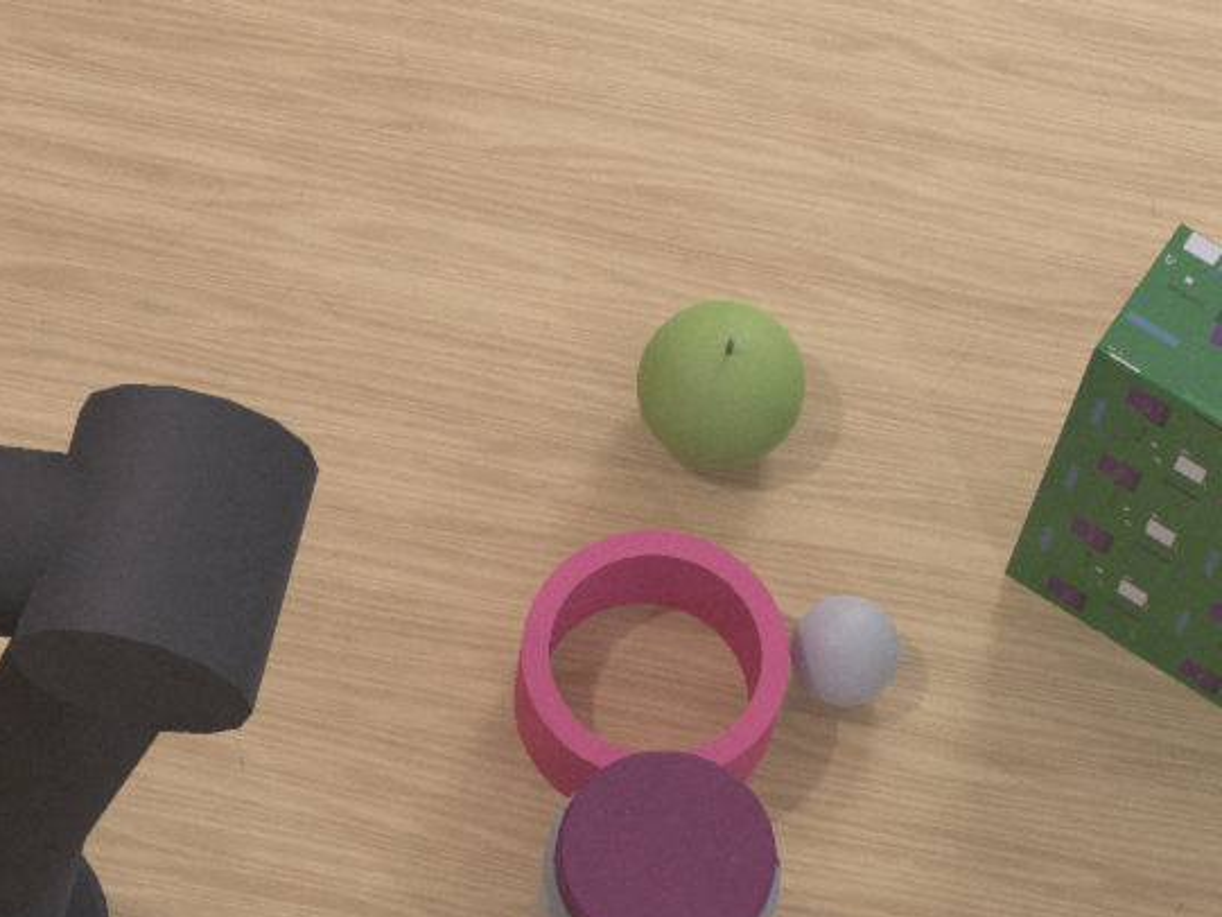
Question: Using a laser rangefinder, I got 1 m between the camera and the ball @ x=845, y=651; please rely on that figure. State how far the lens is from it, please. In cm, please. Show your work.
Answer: Distance from the camera ≈ 100.0 cm, as given
There's nothing to calculate: the depth is 100.0 cm.
